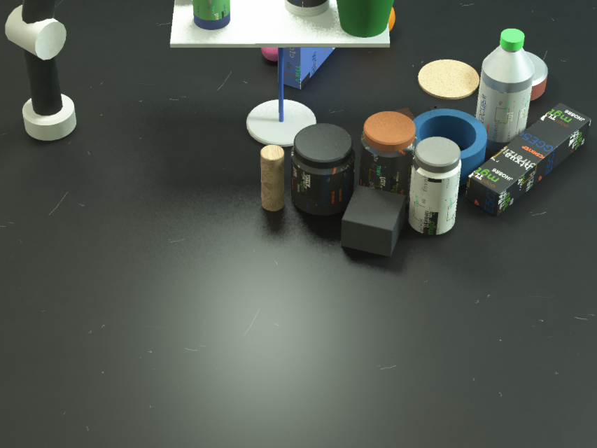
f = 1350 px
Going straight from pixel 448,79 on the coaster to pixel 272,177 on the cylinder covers 0.37 m.
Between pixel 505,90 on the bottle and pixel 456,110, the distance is 0.08 m.
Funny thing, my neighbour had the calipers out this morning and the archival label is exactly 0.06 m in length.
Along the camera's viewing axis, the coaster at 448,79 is 1.95 m out.
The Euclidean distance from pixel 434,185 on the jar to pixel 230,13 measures 0.35 m.
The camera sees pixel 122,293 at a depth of 1.65 m.
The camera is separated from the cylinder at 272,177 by 1.71 m.
